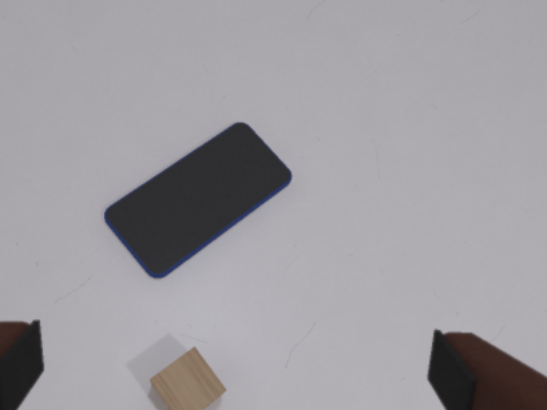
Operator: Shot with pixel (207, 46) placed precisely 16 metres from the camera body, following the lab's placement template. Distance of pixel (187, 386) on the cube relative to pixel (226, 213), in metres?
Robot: approx 0.16 metres
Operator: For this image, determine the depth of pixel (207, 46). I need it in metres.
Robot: It looks closer to 0.55 metres, so I'd double-check that 16 metres.
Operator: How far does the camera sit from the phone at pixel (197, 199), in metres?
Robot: 0.47 metres from the camera.
